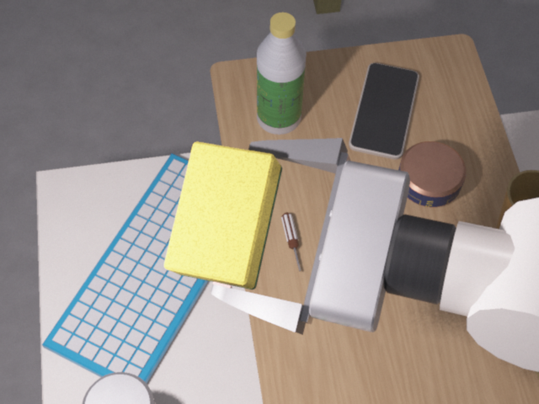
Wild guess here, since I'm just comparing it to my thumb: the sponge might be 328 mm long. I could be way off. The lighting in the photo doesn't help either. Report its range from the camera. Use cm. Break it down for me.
True size: about 10.6 cm
Opposite edges: (209, 280), (238, 149)
Apparent size = sqrt((238 - 209)^2 + (280 - 149)^2) = 134 px
Focal length: about 870 px
Distance from the camera = focal length * true size / apparent size = 870 * 10.6 / 134 = 68.8 cm
